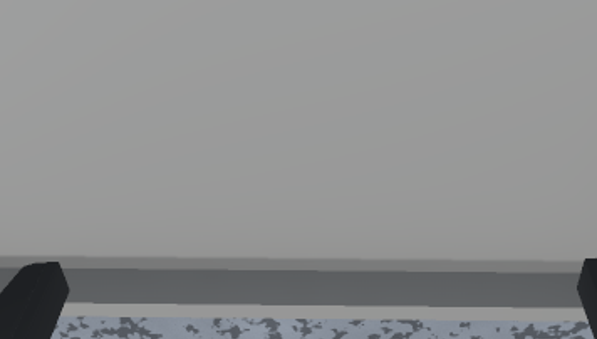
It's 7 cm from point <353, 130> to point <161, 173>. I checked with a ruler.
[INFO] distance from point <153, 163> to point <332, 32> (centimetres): 8
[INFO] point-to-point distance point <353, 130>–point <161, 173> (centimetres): 7
